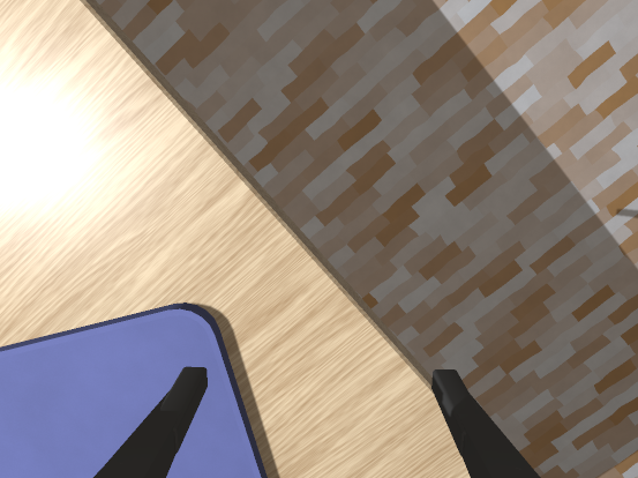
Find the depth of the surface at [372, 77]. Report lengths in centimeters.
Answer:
92.4 cm
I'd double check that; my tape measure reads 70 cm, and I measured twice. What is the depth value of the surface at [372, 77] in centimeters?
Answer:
70 cm
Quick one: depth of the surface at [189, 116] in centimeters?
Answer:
20.1 cm
